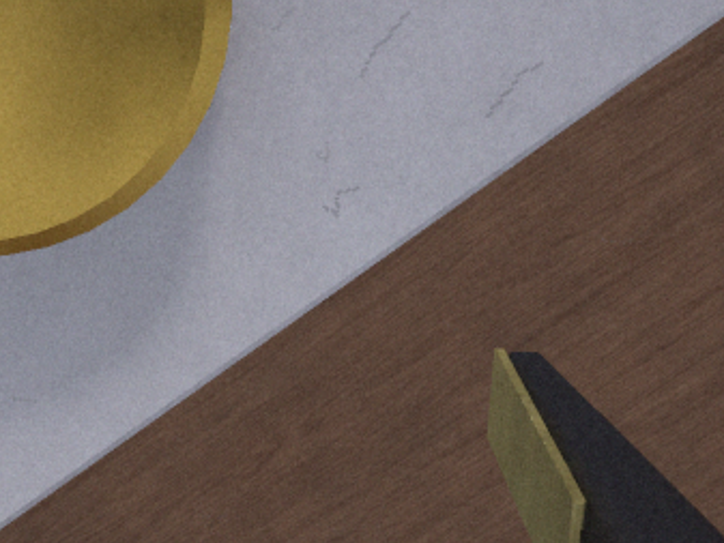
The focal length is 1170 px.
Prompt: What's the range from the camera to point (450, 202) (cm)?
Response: 22.6

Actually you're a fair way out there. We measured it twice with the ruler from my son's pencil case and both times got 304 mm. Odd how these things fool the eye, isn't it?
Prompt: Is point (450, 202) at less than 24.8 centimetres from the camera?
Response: no

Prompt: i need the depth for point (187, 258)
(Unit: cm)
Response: 30.2

